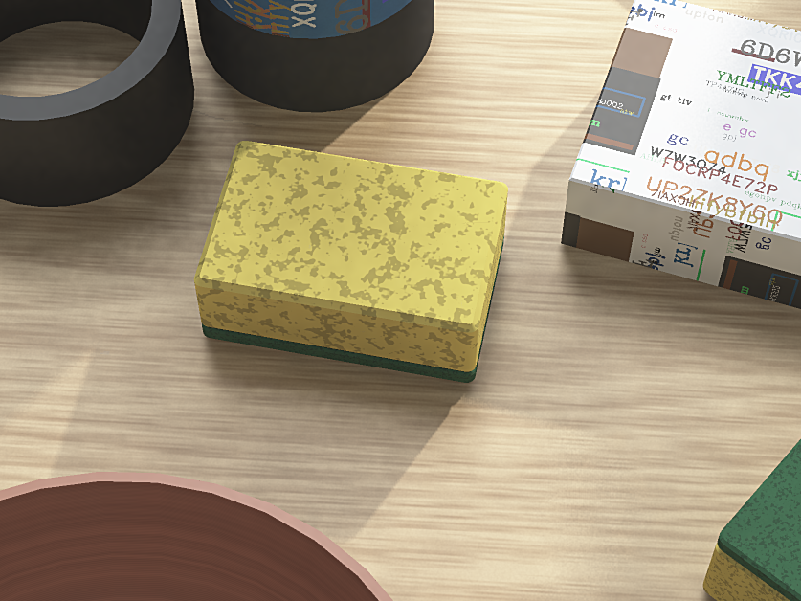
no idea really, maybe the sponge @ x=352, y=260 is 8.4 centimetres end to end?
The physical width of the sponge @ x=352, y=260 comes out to 6.7 centimetres.
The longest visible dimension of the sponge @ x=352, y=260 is 9.4 centimetres.
